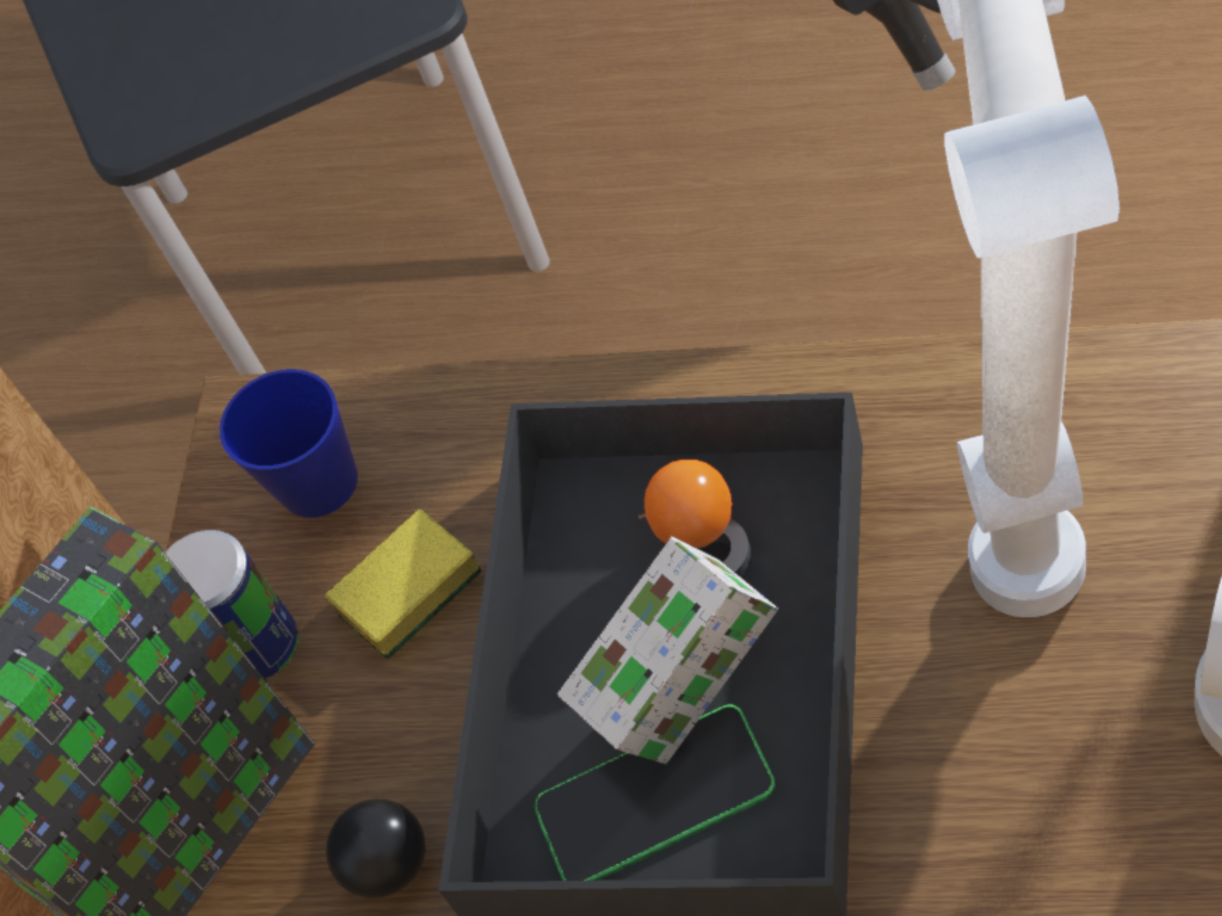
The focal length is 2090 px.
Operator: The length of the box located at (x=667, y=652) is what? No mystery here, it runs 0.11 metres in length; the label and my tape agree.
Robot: 0.11 metres
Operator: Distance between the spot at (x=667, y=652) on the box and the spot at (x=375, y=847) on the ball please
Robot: 0.18 metres
